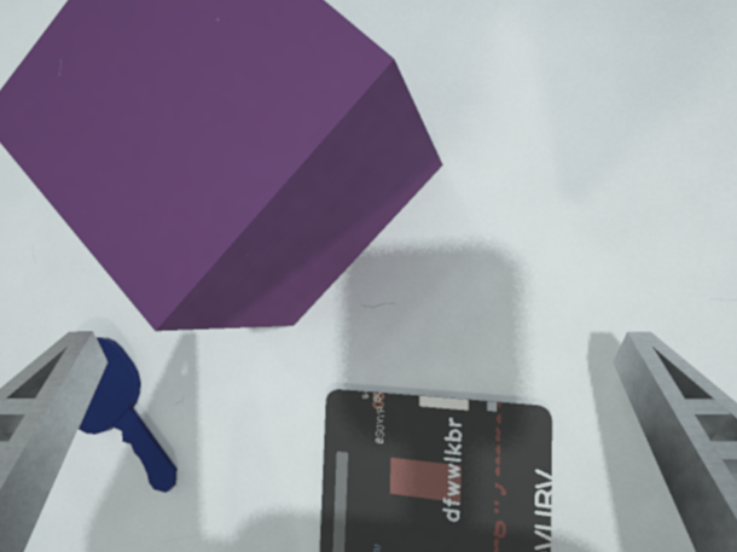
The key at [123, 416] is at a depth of 15 cm.
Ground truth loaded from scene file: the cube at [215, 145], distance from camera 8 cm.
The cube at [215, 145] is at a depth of 8 cm.
